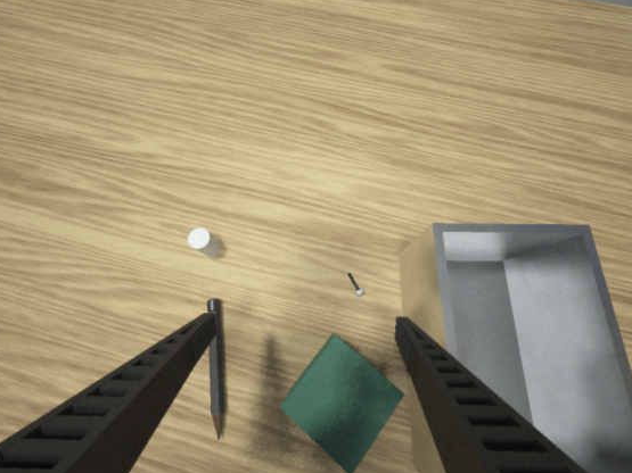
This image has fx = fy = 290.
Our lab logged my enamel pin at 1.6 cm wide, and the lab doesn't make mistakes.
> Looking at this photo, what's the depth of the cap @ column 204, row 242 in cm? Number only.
21.3
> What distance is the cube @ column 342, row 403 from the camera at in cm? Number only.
15.9
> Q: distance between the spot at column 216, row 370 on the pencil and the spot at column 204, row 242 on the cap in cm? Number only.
9
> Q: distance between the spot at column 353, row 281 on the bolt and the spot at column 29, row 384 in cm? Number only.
24.5
